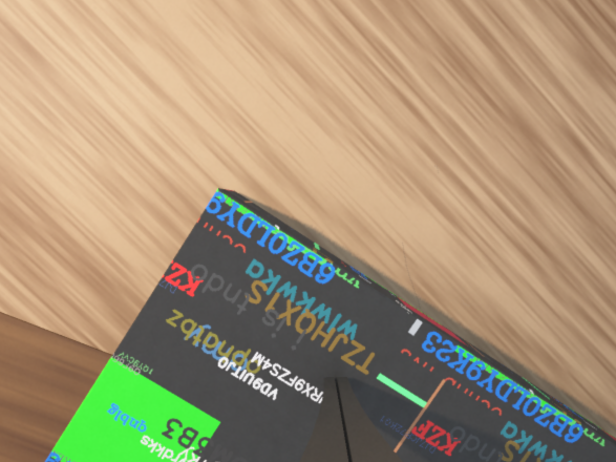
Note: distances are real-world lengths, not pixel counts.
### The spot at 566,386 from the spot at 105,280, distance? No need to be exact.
25 centimetres.

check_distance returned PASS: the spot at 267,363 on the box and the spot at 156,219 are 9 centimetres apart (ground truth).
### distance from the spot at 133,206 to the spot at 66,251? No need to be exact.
4 centimetres.

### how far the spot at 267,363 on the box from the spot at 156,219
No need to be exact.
9 centimetres.

